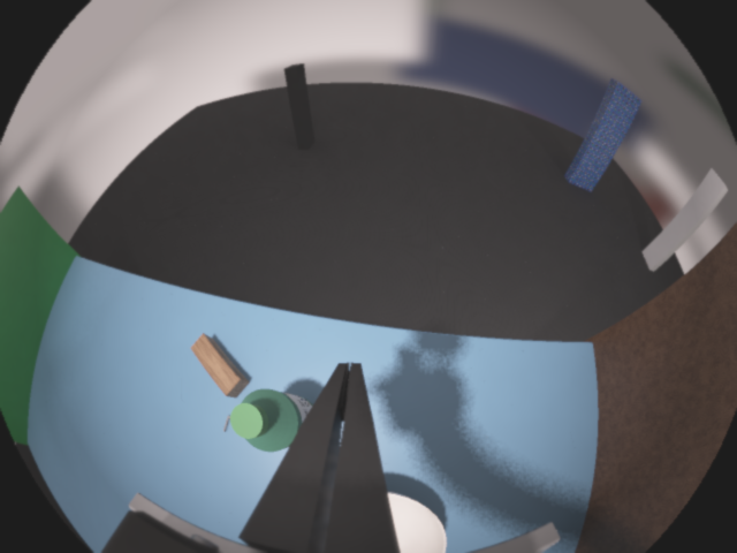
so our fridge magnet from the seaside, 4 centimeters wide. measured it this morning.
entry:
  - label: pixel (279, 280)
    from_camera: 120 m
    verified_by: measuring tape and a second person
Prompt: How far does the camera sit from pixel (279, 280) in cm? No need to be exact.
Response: Roughly 123 centimeters. The 120 m figure must have the wrong number or unit.

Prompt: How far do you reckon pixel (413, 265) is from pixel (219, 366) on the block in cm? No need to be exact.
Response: 111 centimeters.

